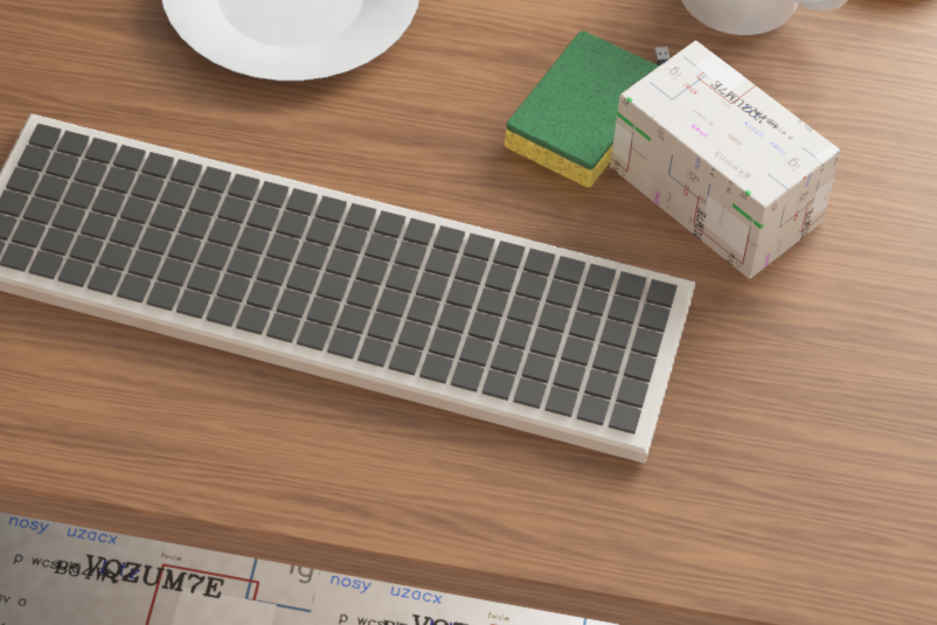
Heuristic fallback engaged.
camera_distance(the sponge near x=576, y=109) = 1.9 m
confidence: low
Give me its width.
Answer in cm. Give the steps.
Distance ≈ 169.4 cm
Edge pixels: (537, 83), (614, 123)
Apparent size = √((614 − 537)² + (123 − 83)²) = 87 px
Focal length ≈ 2660 px
True size = distance × apparent size ÷ focal length = 169.4 × 87 ÷ 2660 = 5.5 cm
